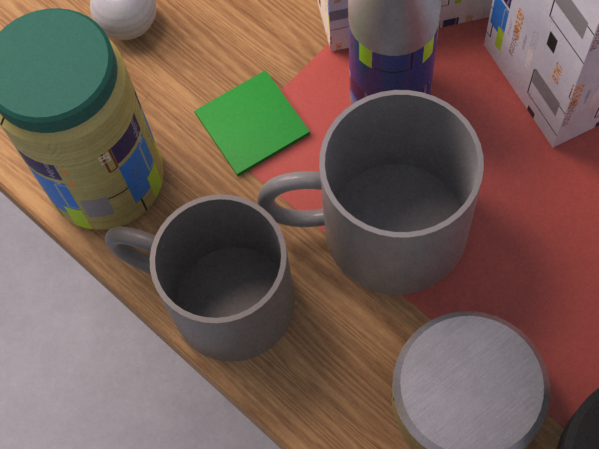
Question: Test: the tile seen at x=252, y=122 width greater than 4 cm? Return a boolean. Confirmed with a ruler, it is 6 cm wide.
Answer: True

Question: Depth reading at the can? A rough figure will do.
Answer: 64 cm.

